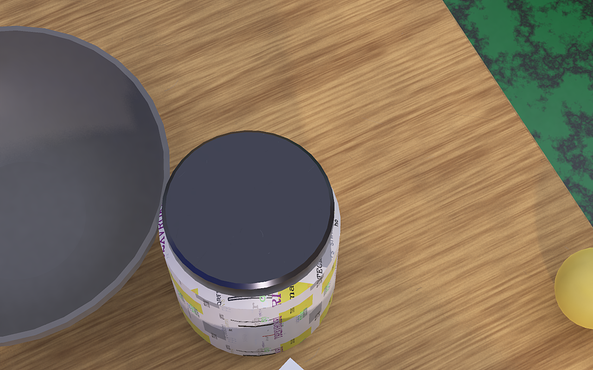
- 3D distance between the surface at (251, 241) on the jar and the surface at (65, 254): 15.2 cm
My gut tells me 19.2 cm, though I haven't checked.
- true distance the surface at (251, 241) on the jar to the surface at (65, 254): 15.2 cm
